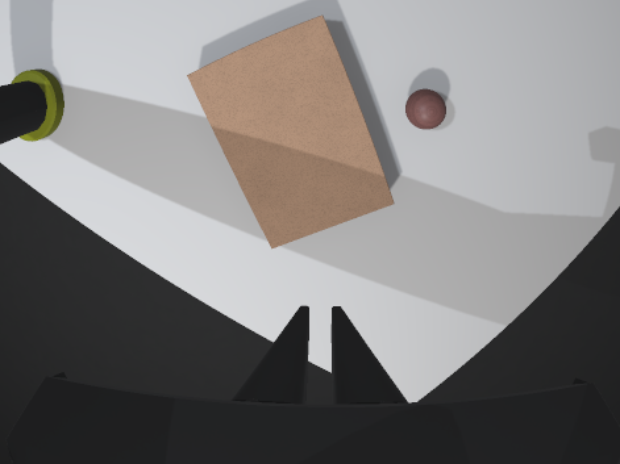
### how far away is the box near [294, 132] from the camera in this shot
roughly 364 mm

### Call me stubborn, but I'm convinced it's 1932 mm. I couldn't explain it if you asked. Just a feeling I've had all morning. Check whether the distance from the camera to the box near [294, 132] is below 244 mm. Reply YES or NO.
NO

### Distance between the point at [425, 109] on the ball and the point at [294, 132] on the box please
roughly 131 mm

